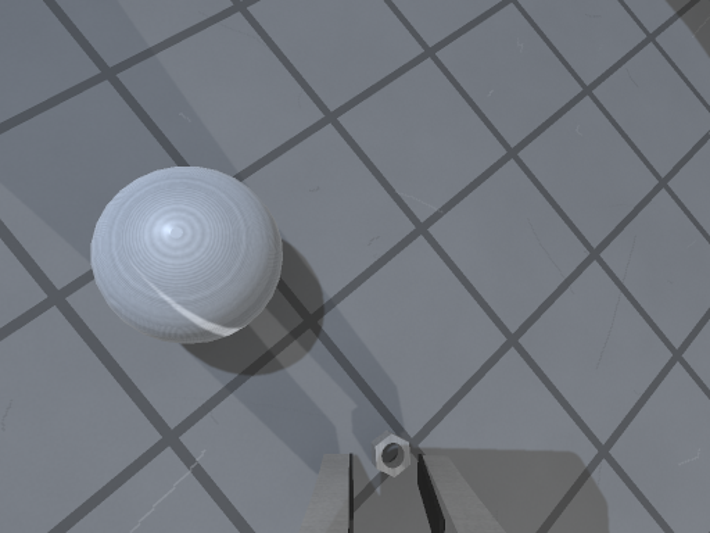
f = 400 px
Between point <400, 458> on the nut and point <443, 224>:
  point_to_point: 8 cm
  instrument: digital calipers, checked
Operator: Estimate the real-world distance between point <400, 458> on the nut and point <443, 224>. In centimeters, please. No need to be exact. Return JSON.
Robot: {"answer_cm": 8}
